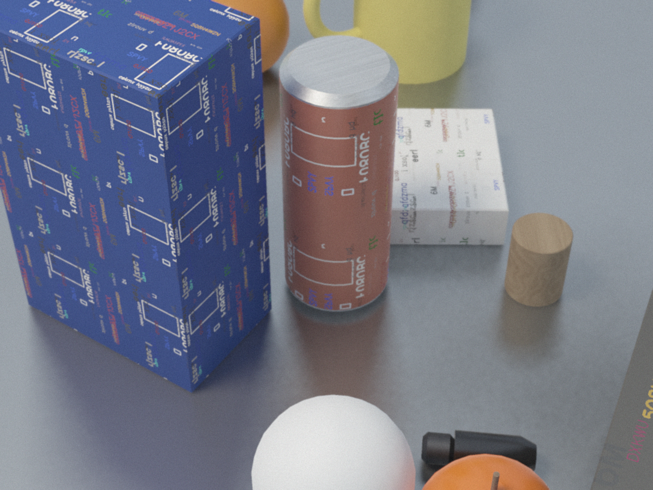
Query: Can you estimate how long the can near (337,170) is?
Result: Approximately 13.8 cm.
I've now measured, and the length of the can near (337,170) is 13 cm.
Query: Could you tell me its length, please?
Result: 13 cm.
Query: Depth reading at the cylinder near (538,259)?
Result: The depth is 54.6 cm.
